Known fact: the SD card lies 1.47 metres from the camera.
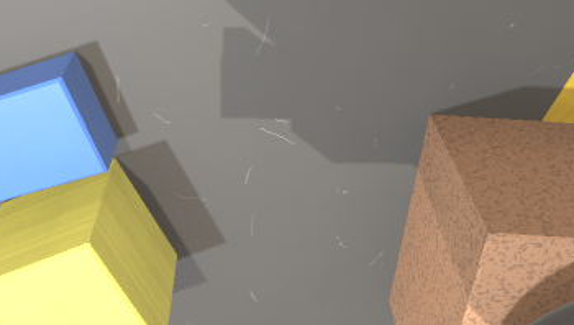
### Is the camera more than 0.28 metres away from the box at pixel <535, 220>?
No.

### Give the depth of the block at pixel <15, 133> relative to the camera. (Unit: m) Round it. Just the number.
0.24

